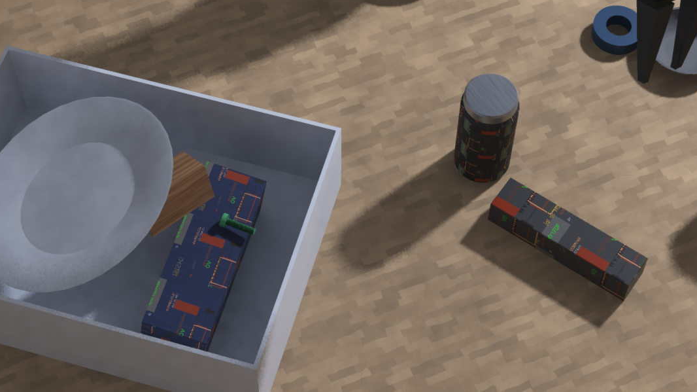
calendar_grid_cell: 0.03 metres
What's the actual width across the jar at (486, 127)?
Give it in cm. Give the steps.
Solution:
Distance ≈ 167.4 cm
Edge pixels: (458, 122), (514, 133)
Size in the image = √((514 - 458)² + (133 - 122)²) = 57 px
Focal length ≈ 1490 px
Real size = distance · size in the image / focal length = 167.4 · 57 / 1490 = 6.4 cm
